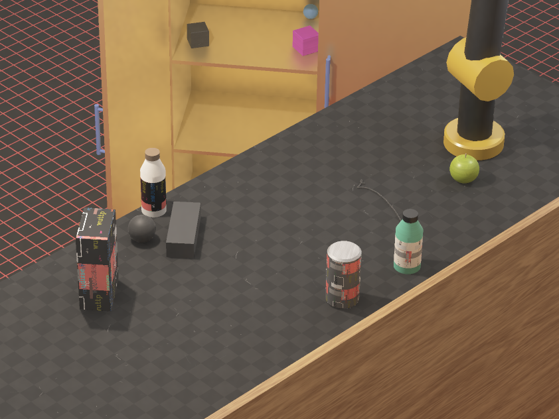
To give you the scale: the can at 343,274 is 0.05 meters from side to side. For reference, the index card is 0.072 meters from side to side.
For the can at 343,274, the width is 0.05 meters.
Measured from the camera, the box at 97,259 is 2.96 meters away.
